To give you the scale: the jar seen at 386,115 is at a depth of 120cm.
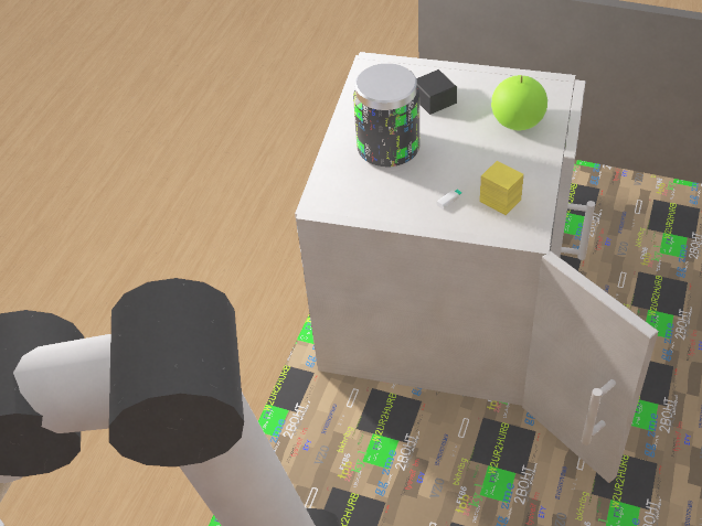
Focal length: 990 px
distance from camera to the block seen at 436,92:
131.6cm
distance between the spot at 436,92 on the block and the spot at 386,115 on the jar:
14.4cm
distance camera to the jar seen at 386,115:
120cm
